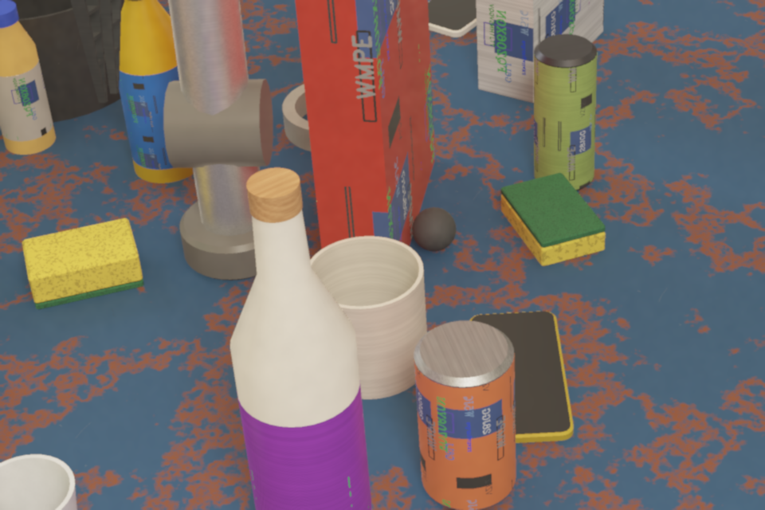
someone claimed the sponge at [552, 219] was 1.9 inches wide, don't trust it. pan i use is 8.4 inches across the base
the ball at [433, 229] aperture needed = 1.4 inches
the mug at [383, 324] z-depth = 44.1 inches
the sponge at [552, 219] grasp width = 2.5 inches
